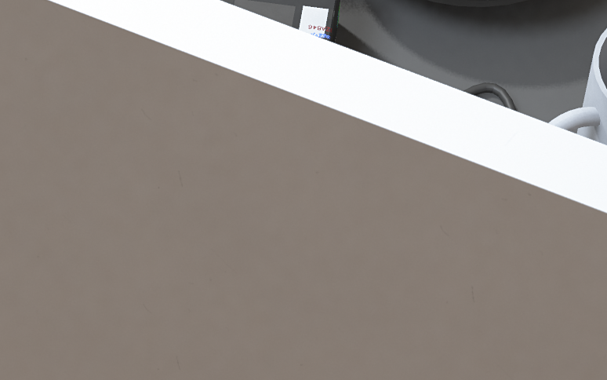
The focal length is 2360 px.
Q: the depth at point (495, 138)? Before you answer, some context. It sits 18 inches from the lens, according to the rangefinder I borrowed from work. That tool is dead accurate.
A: 18 inches
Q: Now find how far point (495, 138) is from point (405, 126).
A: About 0.7 inches
